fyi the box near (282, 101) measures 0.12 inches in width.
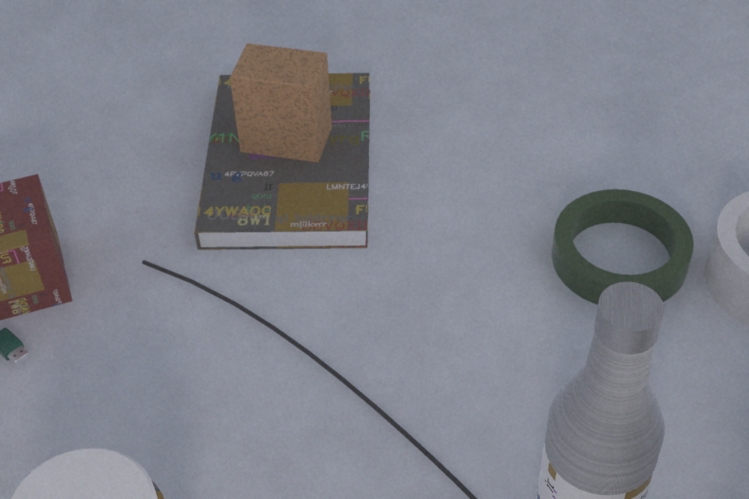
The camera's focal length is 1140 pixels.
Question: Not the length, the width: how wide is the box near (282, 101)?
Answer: I think there's been a mix-up: it looks like 3.1 inches, not 0.12 inches.

